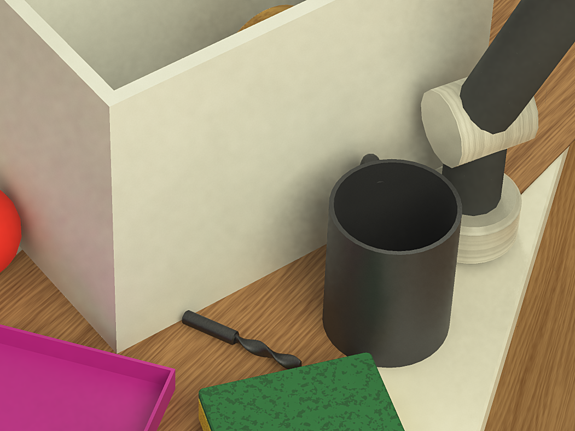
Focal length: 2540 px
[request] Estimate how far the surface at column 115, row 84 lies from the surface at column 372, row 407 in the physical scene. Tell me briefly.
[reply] It comes to 0.34 metres.
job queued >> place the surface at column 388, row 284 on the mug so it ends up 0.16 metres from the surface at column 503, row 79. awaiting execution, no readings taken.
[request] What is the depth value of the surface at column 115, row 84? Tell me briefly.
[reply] Roughly 1.78 metres.
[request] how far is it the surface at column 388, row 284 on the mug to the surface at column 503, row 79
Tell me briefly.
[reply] I'd say 0.15 metres.
